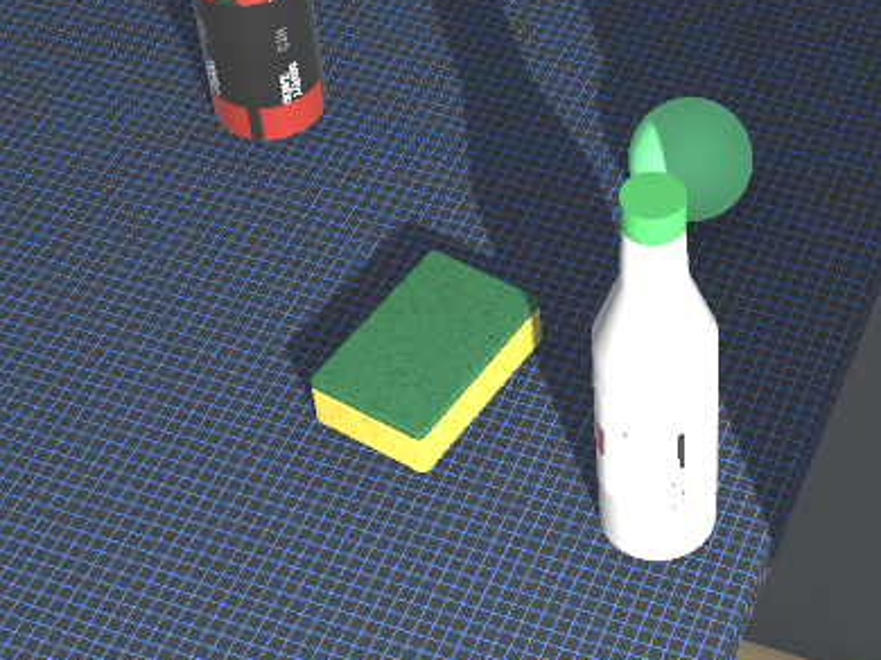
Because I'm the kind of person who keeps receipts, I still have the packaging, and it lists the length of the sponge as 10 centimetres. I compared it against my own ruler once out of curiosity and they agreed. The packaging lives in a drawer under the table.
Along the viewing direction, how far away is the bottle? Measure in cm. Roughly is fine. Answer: 91 centimetres
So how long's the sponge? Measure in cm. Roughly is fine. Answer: 10 centimetres
